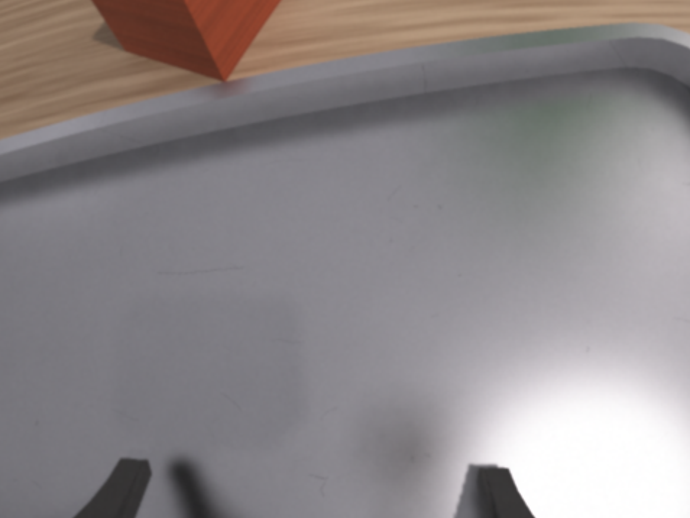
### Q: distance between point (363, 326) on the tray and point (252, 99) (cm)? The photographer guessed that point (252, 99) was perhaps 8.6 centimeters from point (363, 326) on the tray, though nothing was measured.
~6.8 centimeters.

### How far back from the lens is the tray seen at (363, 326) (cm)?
~14.1 centimeters.

